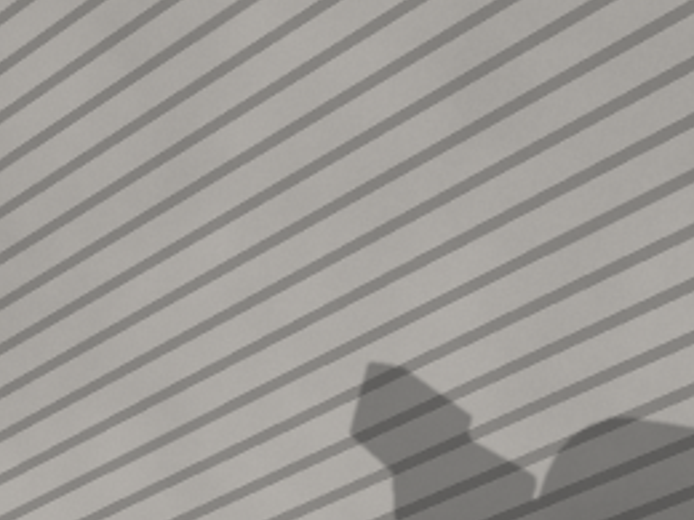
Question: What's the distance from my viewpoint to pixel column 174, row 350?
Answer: 7.7 in

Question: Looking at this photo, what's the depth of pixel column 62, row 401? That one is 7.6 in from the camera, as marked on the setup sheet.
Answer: 7.6 in

